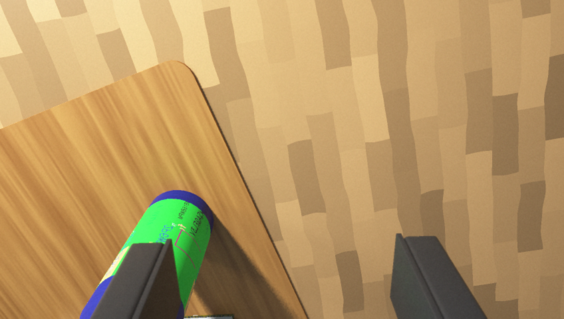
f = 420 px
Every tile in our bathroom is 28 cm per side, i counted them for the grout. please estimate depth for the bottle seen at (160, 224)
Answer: It's about 28 cm away.
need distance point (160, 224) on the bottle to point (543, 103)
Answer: roughly 28 cm
